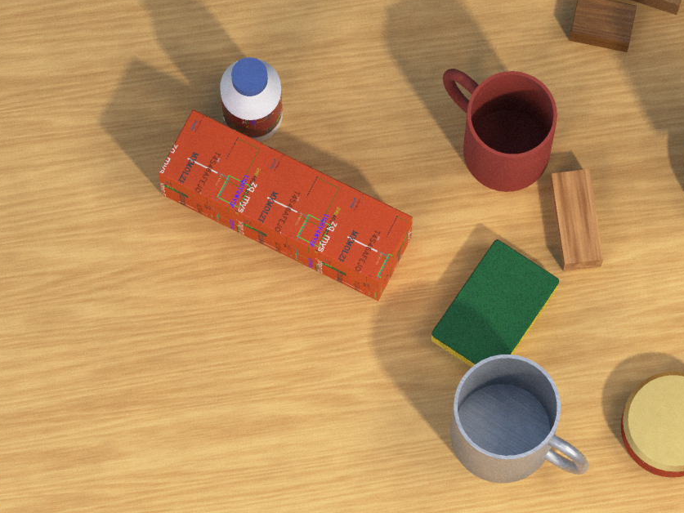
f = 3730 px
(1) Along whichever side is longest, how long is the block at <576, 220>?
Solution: 0.08m.
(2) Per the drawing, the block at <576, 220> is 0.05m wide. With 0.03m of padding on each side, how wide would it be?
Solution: 0.11m.
